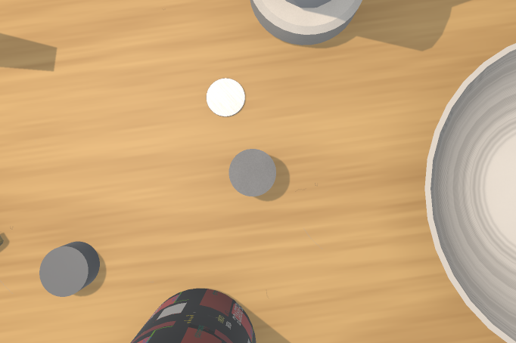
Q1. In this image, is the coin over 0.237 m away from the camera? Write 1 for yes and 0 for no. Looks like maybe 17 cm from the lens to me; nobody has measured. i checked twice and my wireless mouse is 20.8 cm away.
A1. 1.

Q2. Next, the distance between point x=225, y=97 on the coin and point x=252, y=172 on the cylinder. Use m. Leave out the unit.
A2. 0.056

